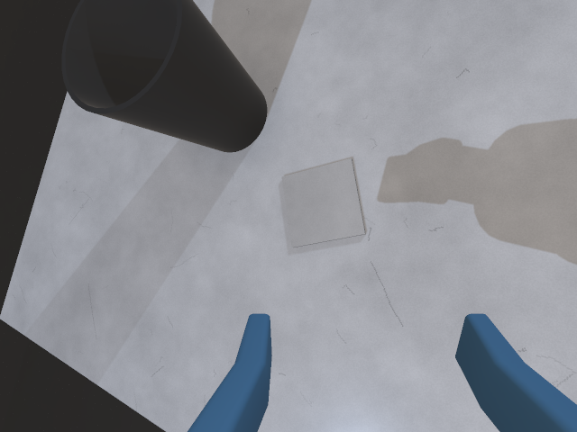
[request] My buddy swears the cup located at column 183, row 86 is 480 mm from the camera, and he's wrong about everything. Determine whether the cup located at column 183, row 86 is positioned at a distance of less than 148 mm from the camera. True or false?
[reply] False
